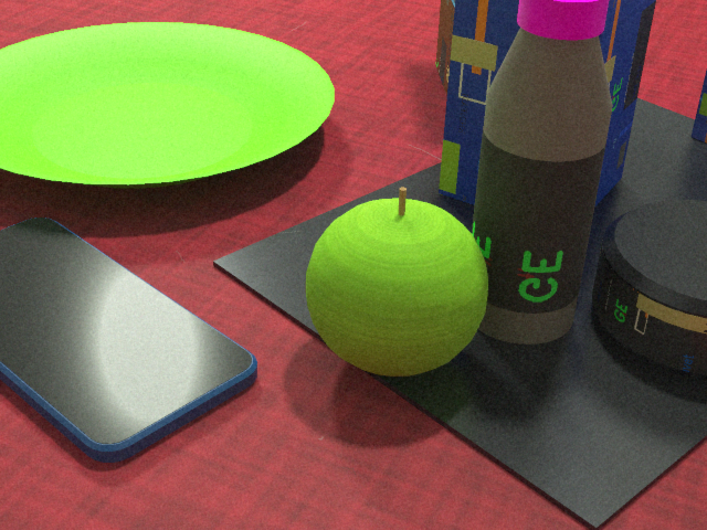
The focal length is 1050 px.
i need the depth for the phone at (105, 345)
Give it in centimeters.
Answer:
39.3 cm
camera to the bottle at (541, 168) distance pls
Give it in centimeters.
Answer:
36.9 cm
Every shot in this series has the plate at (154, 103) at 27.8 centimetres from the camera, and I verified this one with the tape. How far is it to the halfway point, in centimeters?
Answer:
13.9 cm
